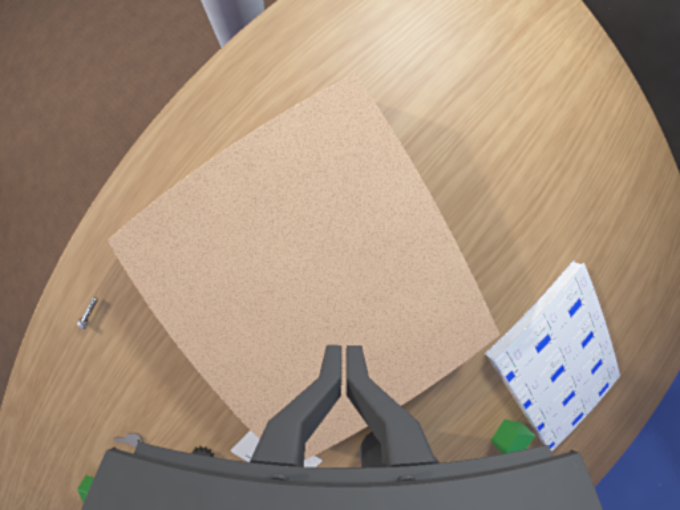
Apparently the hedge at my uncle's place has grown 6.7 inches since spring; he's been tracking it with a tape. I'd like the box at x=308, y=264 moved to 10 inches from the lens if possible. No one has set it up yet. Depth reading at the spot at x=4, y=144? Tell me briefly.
About 35.9 inches from the camera.
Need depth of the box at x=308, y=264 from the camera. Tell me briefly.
About 9.4 inches.
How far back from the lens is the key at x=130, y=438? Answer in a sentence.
The key at x=130, y=438 sits about 11.2 inches away.
